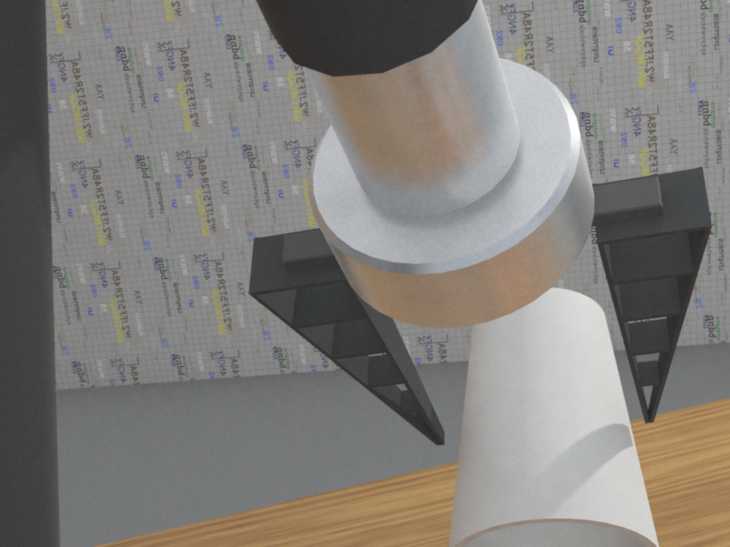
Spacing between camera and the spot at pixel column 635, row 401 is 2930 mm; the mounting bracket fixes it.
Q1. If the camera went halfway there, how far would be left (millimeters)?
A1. It works out to 1465 mm.

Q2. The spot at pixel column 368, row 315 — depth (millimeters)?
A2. Depth: 404 mm.

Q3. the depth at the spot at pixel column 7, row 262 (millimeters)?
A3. 220 mm.

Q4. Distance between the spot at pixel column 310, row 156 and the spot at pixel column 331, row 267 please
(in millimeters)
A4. It comes to 2697 mm.

